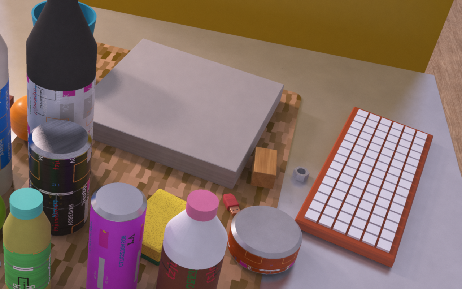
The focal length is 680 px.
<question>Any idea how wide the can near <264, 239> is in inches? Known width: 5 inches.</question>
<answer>The stated value is 5 inches.</answer>
